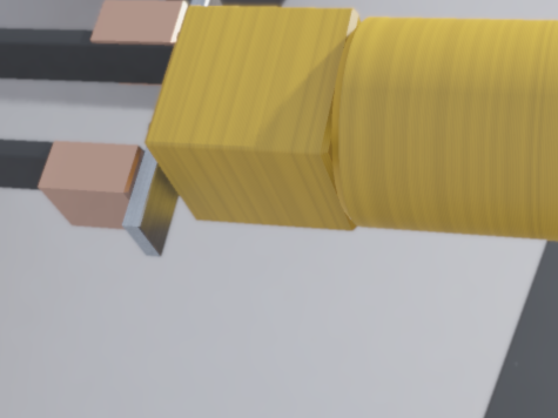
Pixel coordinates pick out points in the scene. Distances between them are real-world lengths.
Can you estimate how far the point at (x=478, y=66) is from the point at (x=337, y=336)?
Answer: 143.6 cm
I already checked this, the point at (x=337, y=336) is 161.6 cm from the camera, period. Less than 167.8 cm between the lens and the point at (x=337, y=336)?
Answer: yep
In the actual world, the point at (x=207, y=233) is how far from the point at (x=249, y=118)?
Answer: 145.7 cm
